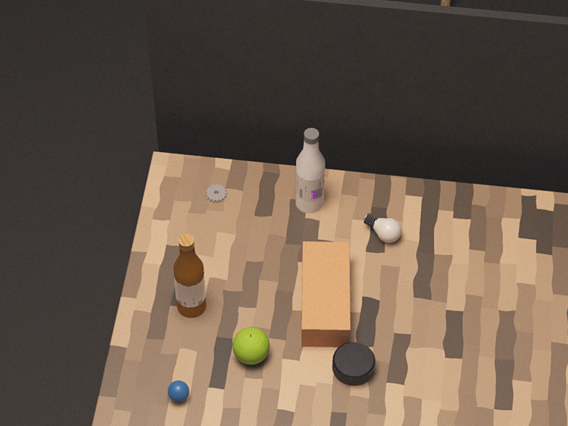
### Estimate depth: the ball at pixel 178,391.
That's 303 centimeters.

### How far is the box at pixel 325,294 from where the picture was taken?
Around 314 centimeters.

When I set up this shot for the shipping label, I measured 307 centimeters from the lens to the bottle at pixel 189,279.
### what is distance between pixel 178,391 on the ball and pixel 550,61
I get 100 centimeters.

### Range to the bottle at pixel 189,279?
Depth: 307 centimeters.

